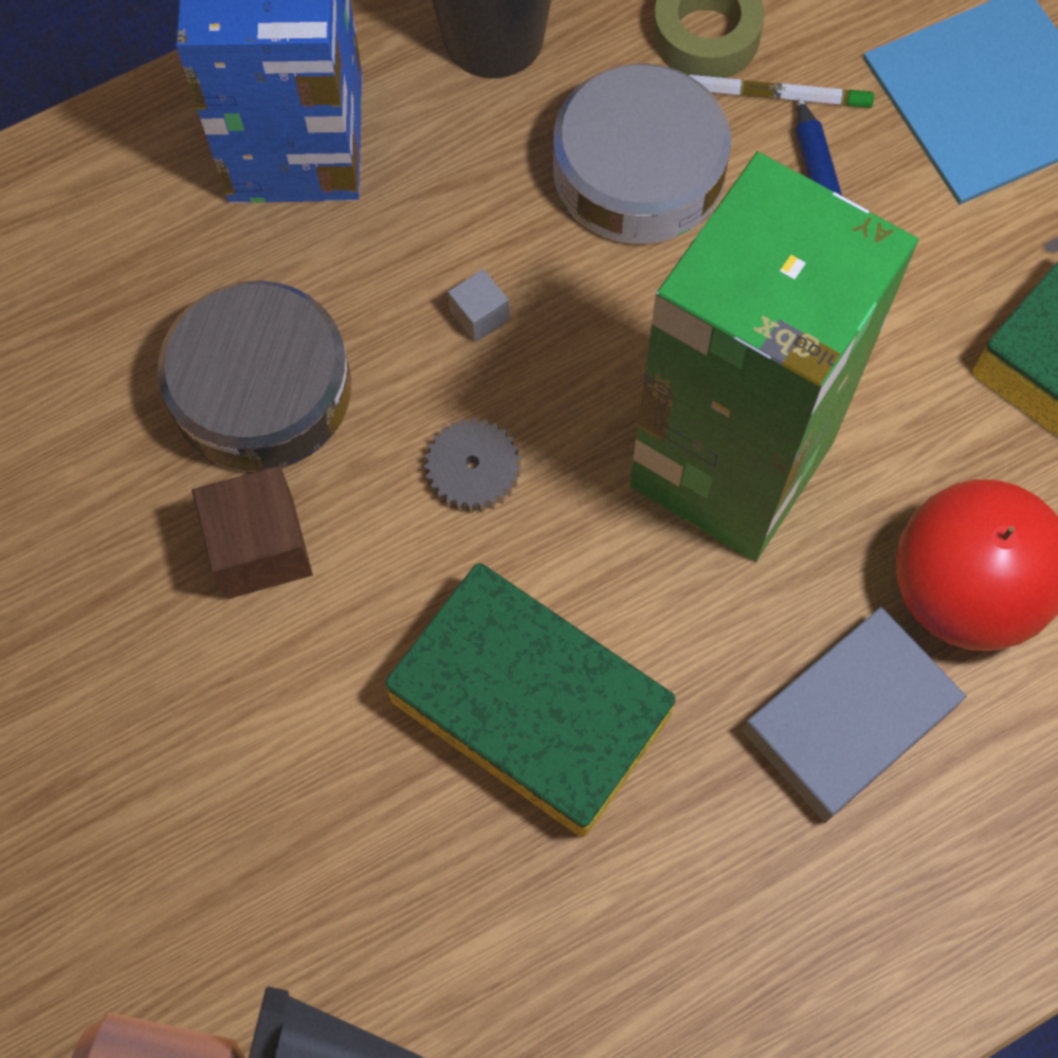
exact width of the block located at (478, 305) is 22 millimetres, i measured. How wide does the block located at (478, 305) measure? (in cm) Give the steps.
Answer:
True size = 2.2 cm (given)
Answer: 2.2 cm
